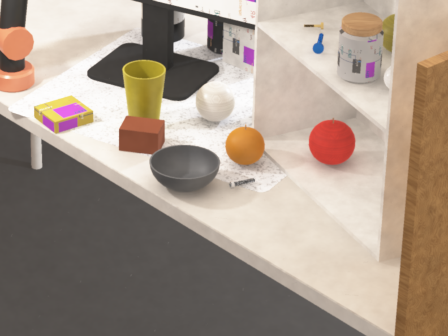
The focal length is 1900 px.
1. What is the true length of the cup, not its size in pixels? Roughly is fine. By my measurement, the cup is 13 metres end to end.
Roughly 0.1 metres. The 13 metres figure must have the wrong number or unit.
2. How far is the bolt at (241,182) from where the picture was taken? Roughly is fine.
Maybe 3.3 metres.
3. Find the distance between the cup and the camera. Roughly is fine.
The depth is 3.4 metres.
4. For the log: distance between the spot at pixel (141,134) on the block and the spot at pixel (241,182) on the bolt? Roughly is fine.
I get 0.2 metres.
